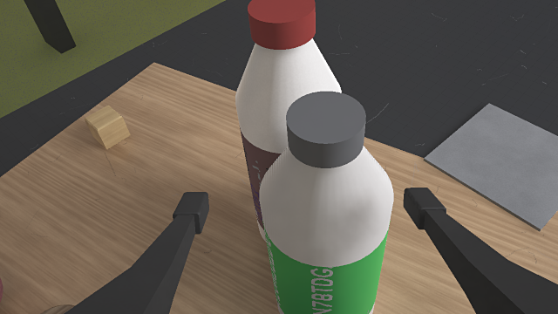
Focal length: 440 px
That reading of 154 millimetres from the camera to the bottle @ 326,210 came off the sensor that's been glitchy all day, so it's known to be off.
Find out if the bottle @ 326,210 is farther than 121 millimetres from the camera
yes

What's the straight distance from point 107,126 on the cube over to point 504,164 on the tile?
314 millimetres

